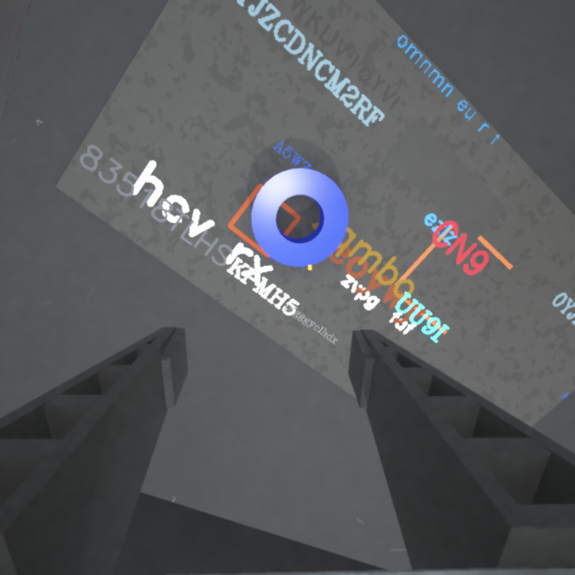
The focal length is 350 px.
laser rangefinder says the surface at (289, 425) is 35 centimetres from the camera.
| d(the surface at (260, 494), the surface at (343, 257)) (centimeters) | 27 |
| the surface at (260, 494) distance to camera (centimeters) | 38 |
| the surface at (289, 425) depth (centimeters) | 35 |
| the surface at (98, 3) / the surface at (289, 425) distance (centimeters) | 37 |
